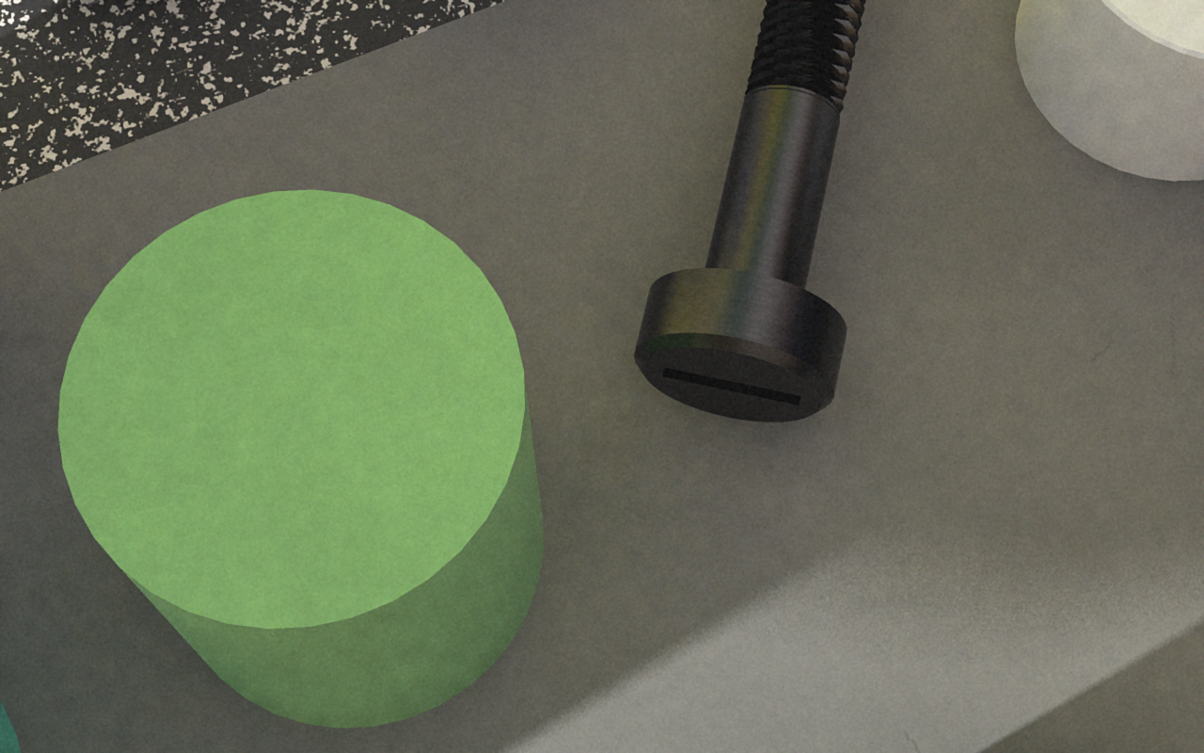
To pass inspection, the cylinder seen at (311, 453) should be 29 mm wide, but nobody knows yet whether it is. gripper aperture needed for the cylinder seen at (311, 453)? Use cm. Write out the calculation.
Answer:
Distance ≈ 23.8 cm
Endpoints: (154, 604), (495, 294)
Apparent size = √((495 − 154)² + (604 − 294)²) = 461 px
Focal length ≈ 1950 px
Real size = distance × apparent size / focal length = 23.8 × 461 / 1950 = 5.6 cm
